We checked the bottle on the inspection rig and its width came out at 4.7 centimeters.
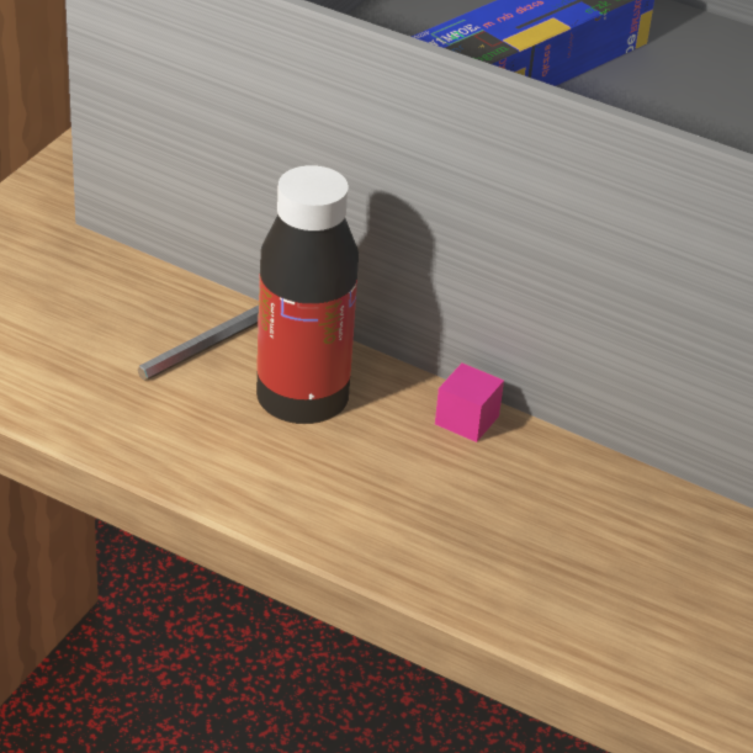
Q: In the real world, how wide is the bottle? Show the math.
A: Actual size: about 4.7 cm (your figure)
There's nothing to calculate: the width is 4.7 cm.
